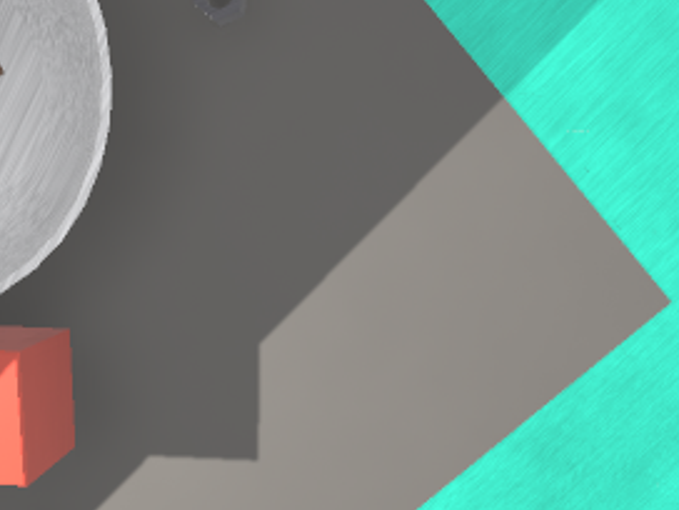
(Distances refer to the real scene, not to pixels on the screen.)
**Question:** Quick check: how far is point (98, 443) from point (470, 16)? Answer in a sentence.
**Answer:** The 3D distance between point (98, 443) and point (470, 16) comes to 21.5 centimetres.

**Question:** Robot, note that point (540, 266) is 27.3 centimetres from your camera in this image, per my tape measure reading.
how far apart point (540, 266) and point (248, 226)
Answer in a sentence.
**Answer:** The 3D distance between point (540, 266) and point (248, 226) comes to 11.1 centimetres.

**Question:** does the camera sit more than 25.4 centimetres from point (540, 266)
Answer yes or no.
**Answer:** yes

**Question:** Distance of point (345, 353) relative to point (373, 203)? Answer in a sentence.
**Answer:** Between point (373, 203) and point (345, 353), the distance is 5.8 centimetres.

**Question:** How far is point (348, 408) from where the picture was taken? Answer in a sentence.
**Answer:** The camera depth at point (348, 408) is 28.2 centimetres.

